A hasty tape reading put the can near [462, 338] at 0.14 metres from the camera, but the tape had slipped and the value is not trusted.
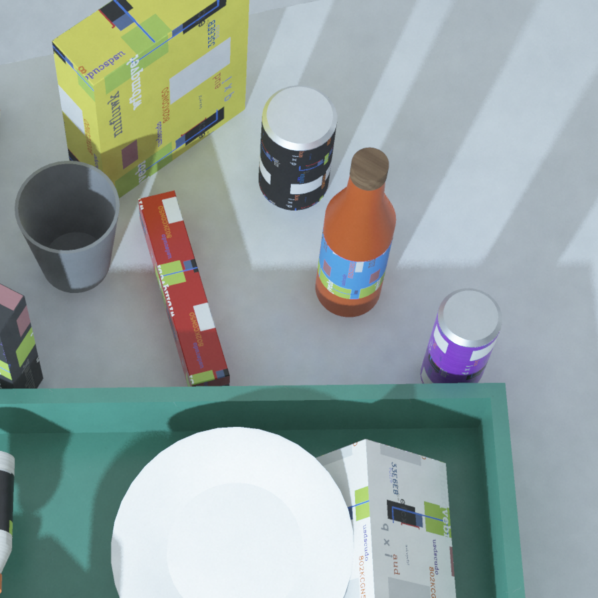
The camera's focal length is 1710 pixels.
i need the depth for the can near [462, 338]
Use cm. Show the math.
True size ≈ 5.2 cm
Endpoints: (432, 330), (492, 349)
Size in the image = √((492 − 432)² + (349 − 330)²) = 63 px
Distance from the camera = focal length × true size ÷ size in the image = 1710 × 5.2 ÷ 63 = 141.1 cm
